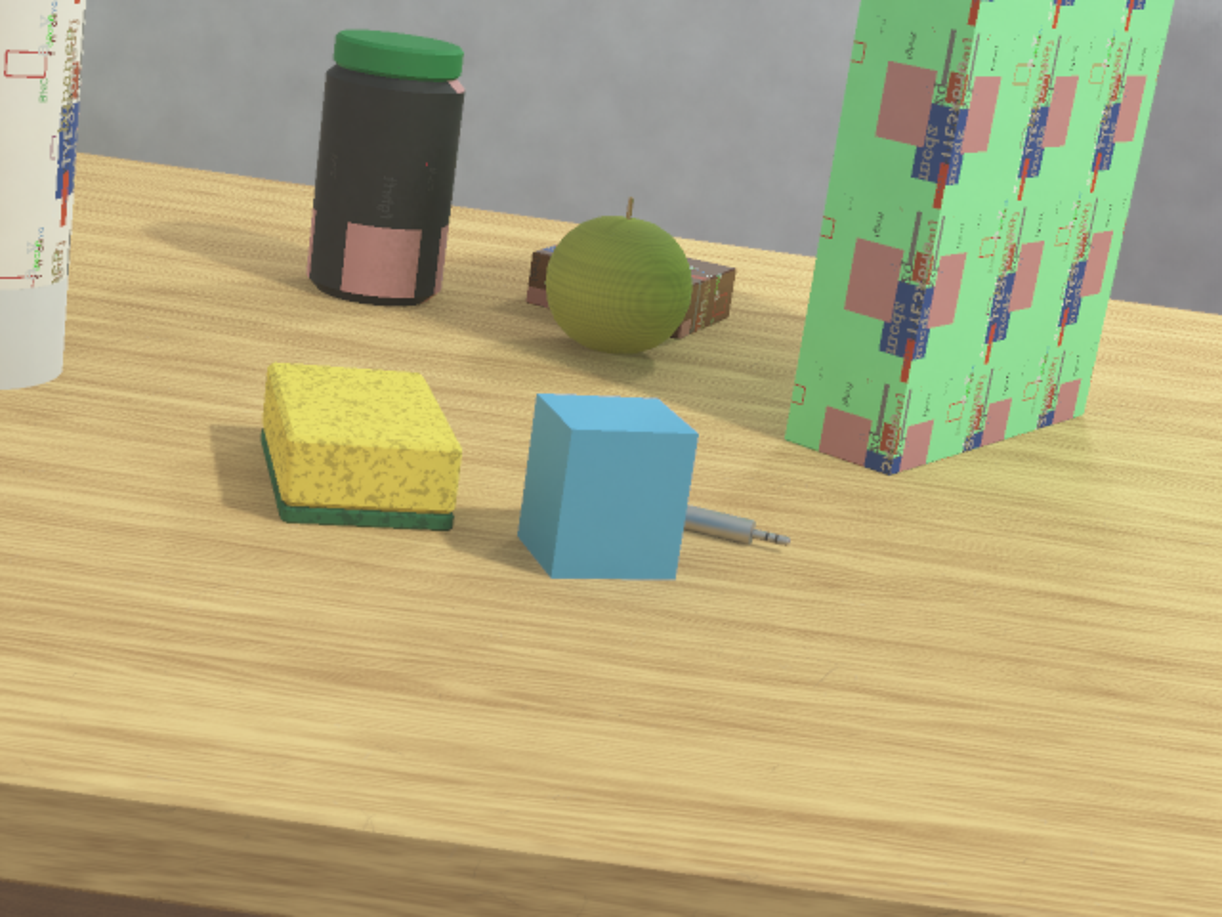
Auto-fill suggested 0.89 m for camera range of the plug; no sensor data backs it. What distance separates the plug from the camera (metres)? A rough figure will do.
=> 0.73 m
